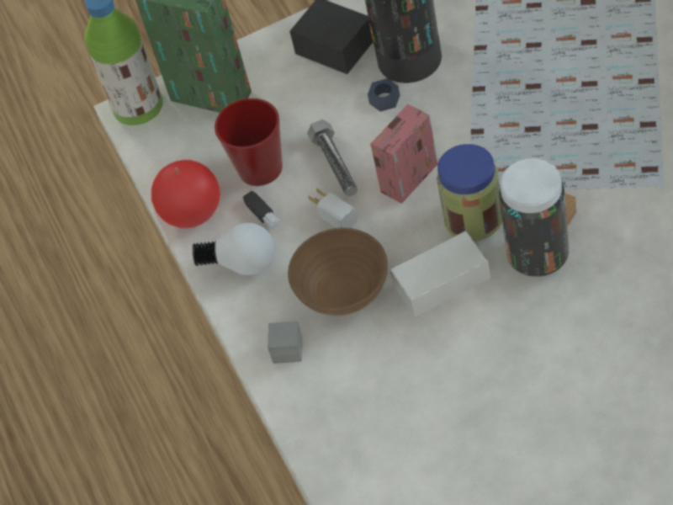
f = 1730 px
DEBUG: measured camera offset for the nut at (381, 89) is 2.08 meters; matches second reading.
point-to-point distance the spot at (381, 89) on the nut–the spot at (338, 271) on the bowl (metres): 0.27
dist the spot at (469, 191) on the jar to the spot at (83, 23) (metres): 1.66
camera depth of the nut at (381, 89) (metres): 2.08
